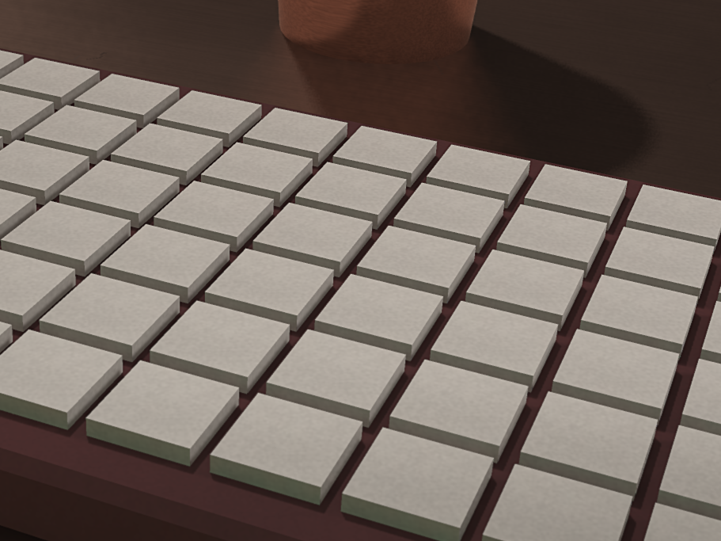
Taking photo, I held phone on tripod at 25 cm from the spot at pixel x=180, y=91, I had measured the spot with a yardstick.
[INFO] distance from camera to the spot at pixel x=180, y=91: 25 cm
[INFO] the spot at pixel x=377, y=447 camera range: 16 cm
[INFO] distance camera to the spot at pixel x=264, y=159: 22 cm
